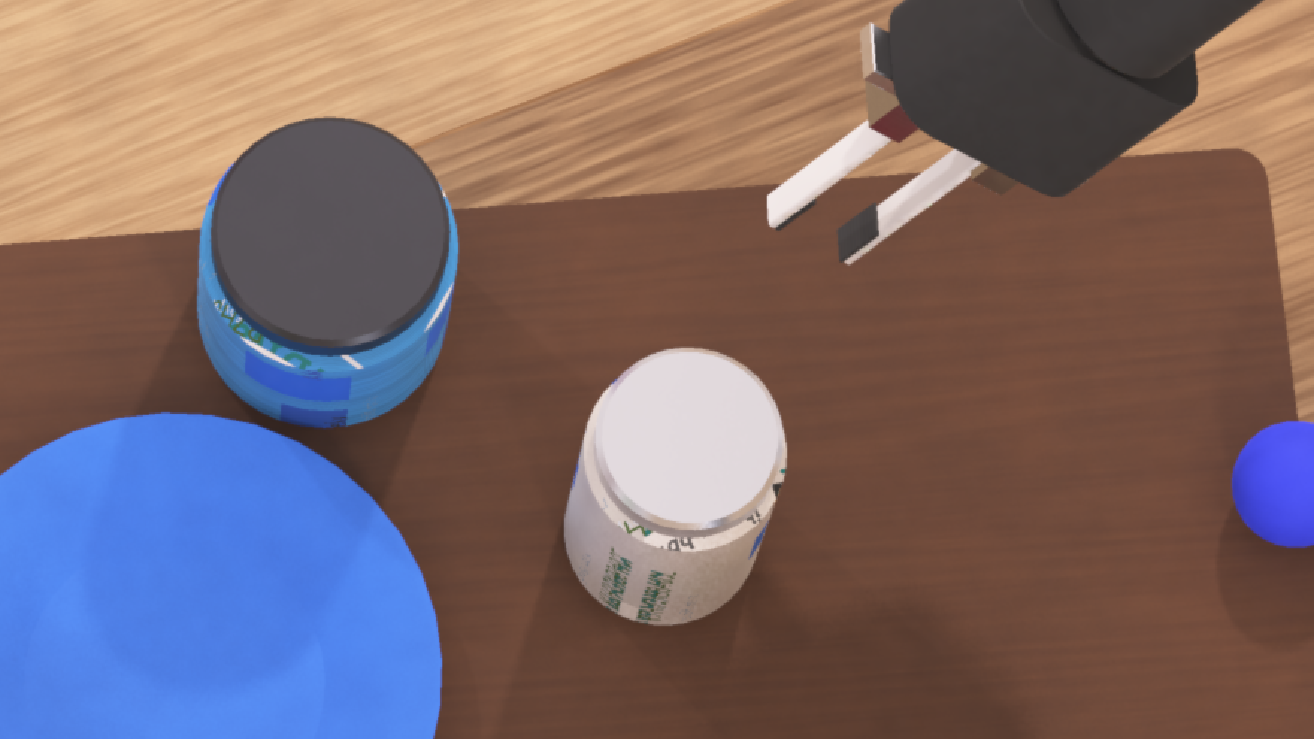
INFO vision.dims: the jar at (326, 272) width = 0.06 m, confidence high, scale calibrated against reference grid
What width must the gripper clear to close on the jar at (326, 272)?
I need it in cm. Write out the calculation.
Real span ~ 6.0 cm (as stated)
No estimate is needed, so the answer is 6.0 cm.
